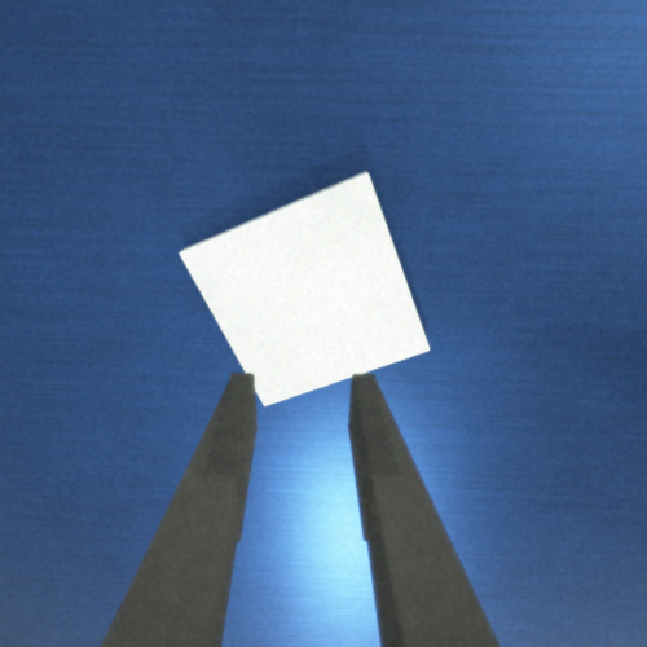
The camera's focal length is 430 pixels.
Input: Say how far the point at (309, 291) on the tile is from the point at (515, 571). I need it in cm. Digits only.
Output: 21.2
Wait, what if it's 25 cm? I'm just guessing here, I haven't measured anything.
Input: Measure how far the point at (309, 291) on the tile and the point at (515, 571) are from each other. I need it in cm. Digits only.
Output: 21.2
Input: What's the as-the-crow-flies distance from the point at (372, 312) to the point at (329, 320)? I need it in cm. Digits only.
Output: 1.8
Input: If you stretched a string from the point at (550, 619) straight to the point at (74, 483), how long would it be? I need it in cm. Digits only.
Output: 29.4
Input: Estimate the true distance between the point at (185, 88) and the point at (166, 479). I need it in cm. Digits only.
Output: 18.6
